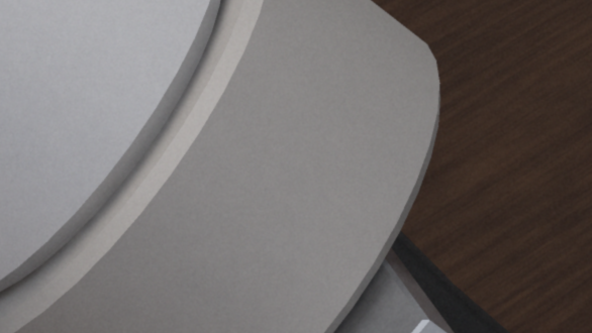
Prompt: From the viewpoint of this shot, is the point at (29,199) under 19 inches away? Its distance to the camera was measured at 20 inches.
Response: No

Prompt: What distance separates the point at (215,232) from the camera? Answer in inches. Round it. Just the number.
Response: 20

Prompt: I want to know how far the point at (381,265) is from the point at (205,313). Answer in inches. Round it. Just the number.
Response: 1

